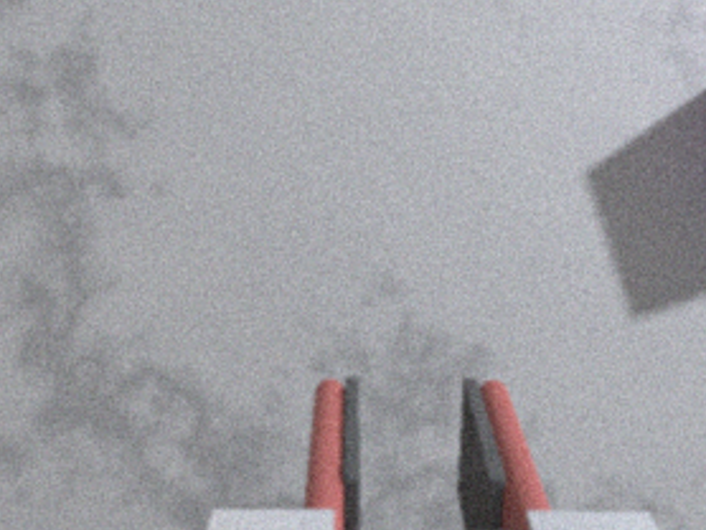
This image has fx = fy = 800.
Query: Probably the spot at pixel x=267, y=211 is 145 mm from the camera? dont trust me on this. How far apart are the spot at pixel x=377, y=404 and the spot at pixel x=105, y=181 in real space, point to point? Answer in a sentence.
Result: Measured in 3D, the distance from the spot at pixel x=377, y=404 to the spot at pixel x=105, y=181 is 81 mm.
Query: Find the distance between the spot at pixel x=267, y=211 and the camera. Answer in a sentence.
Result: The distance between the lens and the spot at pixel x=267, y=211 is 188 mm.
